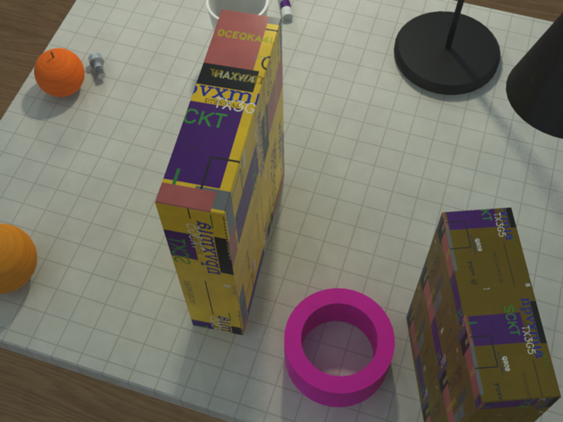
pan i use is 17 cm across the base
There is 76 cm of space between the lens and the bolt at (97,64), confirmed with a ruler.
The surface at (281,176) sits 68.8 cm from the camera.
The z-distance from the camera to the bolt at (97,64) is 76 cm.
